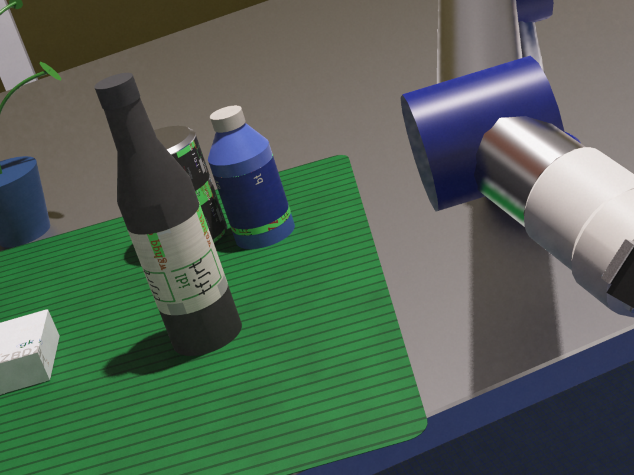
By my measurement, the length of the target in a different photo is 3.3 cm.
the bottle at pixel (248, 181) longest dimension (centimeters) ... 13.5
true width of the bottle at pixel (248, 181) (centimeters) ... 5.7
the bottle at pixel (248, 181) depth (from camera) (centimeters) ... 104.6
